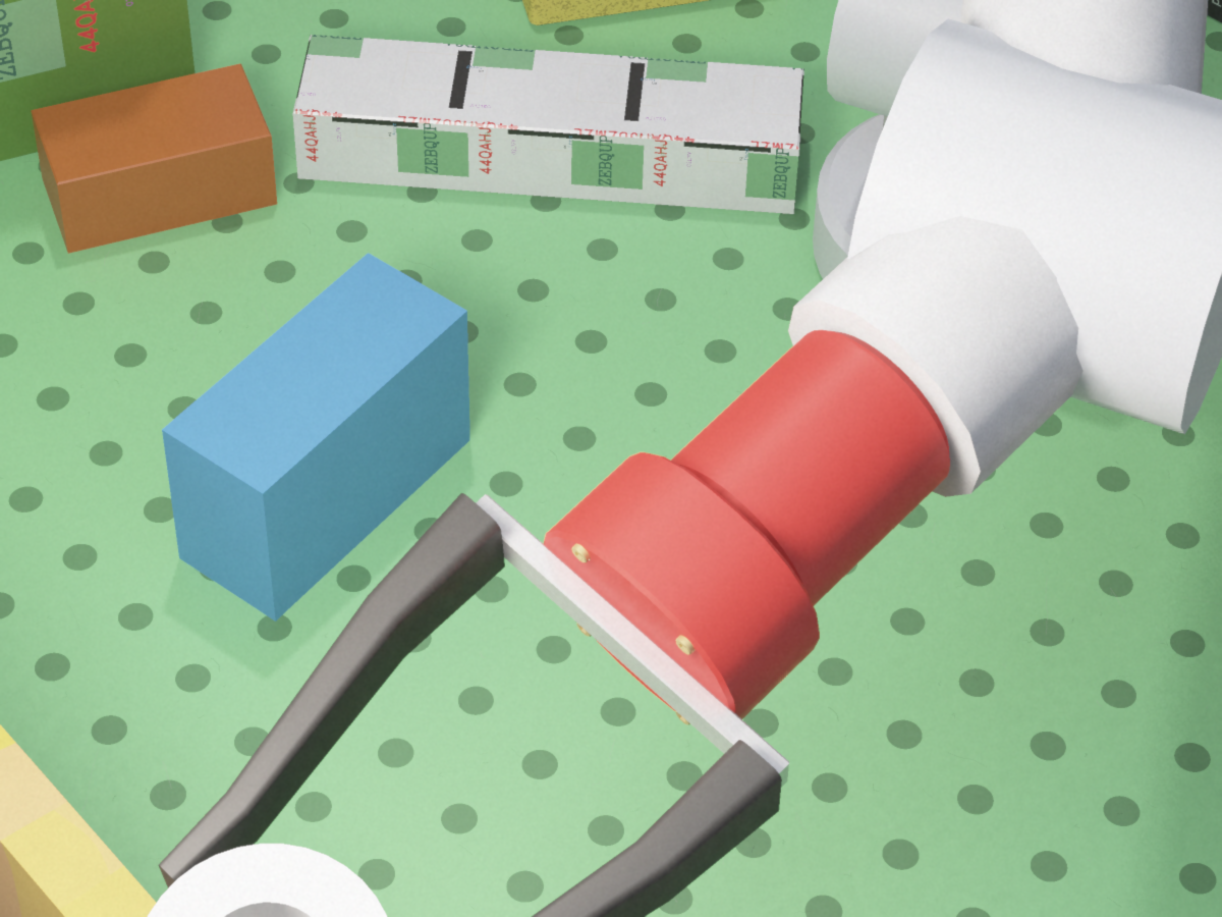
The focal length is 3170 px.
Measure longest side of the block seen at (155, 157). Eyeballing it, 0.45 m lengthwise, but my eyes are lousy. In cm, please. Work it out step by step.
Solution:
Depth: about 122.6 cm
Opposite edges: (44, 183), (268, 130)
Size in pixels = sqrt((268 - 44)^2 + (183 - 130)^2) = 230 px
Actual size = depth * size in pixels / focal length = 122.6 * 230 / 3170 = 8.9 cm
